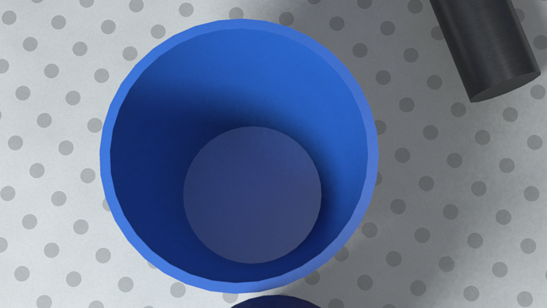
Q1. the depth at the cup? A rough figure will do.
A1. 39 centimetres.

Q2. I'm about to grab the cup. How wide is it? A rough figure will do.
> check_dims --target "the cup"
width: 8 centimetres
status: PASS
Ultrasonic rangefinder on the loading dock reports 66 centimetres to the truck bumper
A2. 8 centimetres.

